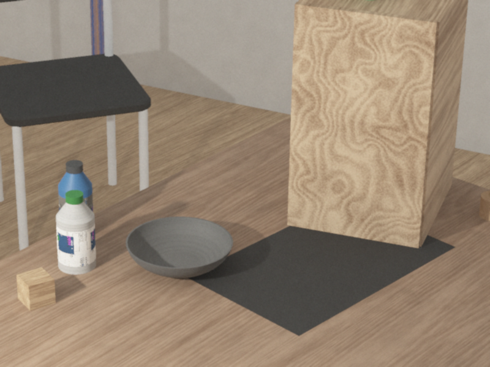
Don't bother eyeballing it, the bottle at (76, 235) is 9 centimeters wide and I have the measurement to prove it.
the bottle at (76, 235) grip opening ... 9 centimeters
